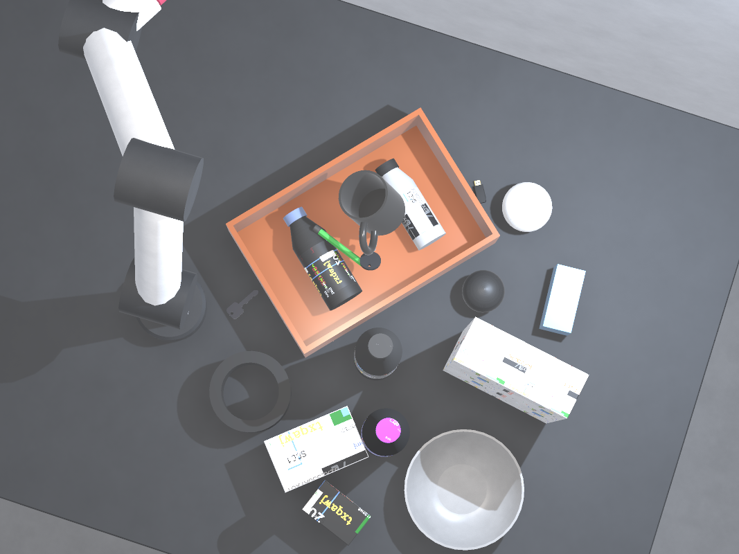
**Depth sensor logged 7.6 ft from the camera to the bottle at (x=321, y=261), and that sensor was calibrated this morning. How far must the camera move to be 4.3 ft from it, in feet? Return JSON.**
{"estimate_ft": 3.3}

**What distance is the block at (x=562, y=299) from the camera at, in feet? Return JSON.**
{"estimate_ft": 7.6}

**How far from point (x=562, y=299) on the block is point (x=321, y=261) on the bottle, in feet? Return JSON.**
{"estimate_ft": 1.1}

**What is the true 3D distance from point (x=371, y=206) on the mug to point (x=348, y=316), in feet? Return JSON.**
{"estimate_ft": 0.5}

